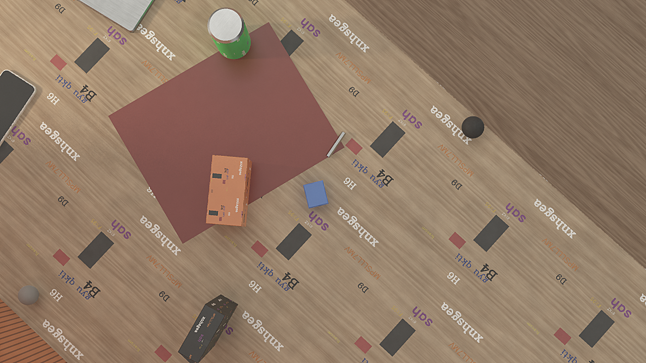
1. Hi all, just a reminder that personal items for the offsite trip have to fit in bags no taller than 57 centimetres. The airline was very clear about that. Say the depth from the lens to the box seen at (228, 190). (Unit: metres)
1.27
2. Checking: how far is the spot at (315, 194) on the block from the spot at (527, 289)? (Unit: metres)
0.44
